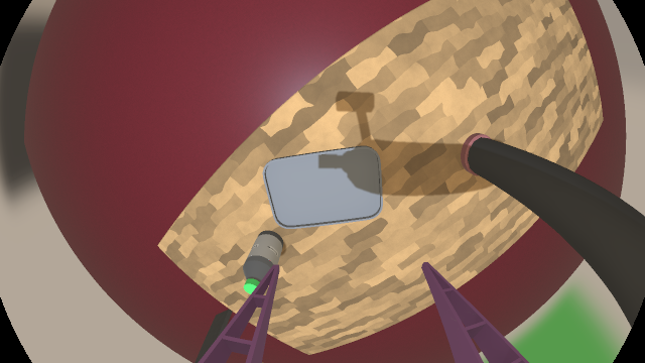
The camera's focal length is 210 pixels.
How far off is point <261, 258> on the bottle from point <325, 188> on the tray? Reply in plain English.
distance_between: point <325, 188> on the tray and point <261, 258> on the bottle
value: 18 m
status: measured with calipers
I think there's been a mix-up: it looks like 18 cm, not 18 m.
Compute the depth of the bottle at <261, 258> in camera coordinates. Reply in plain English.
Roughly 36 cm.
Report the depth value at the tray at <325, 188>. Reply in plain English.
Its depth is about 41 cm.
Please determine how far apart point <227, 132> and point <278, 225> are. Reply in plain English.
I'd say 83 cm.
